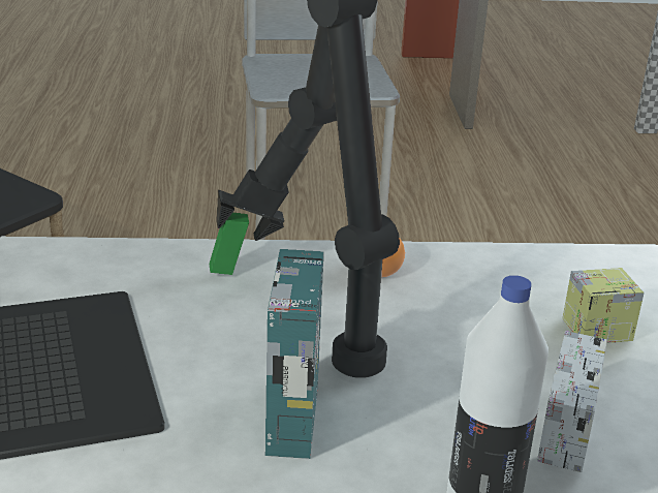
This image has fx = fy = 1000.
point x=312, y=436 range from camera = 128.8 centimetres
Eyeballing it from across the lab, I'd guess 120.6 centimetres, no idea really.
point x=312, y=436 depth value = 128.8 centimetres
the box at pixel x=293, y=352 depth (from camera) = 118.1 centimetres
